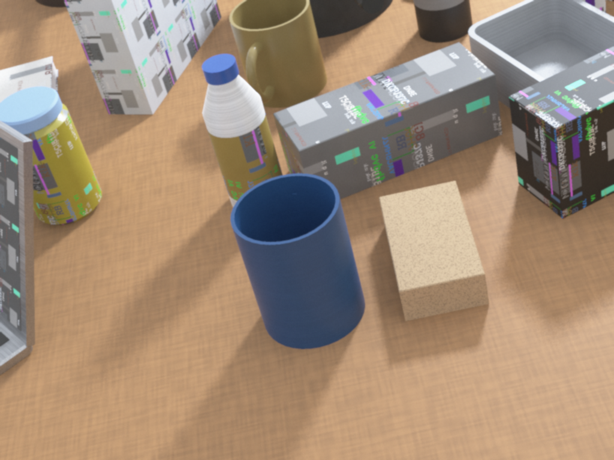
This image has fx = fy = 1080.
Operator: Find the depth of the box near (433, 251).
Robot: 34.1 in.
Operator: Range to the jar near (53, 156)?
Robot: 39.7 in.
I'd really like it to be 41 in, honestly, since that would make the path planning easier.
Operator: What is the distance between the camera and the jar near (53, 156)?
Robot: 39.7 in.
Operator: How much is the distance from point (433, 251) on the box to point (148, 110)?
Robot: 17.6 in.
